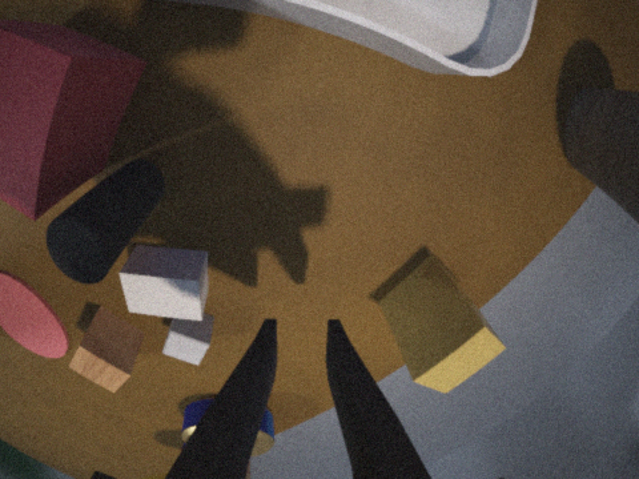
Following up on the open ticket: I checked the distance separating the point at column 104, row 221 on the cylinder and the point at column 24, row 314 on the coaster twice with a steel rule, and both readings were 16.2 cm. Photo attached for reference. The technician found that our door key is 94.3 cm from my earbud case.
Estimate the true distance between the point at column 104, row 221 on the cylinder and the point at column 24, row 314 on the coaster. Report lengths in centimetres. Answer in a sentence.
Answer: From the point at column 104, row 221 on the cylinder to the point at column 24, row 314 on the coaster it is 16.2 cm.
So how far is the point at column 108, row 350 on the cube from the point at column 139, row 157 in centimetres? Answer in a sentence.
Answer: The vector from the point at column 108, row 350 on the cube to the point at column 139, row 157 has a length of 10 cm.
